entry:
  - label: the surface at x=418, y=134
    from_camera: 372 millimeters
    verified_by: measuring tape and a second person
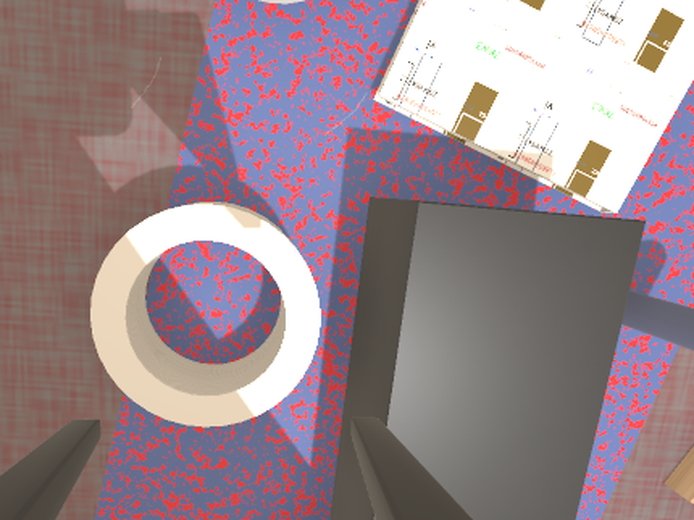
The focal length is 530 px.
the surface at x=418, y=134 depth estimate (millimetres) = 372
